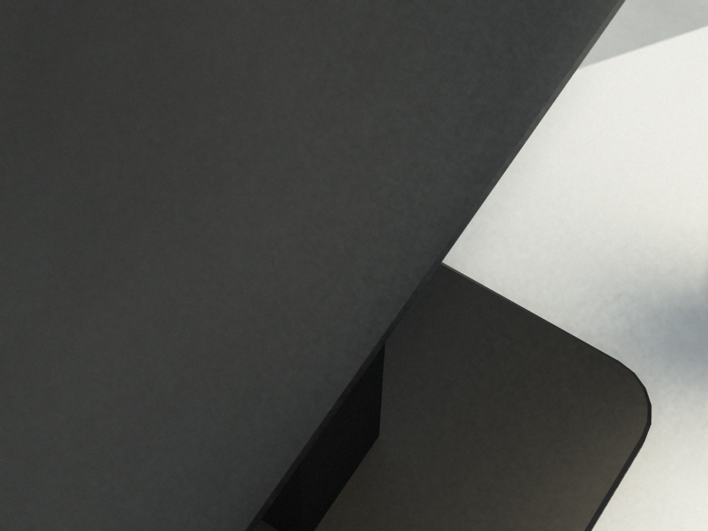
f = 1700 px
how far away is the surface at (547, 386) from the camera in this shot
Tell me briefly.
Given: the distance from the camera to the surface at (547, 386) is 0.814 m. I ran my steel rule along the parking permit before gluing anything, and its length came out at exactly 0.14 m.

Based on your figure, 0.814 m.

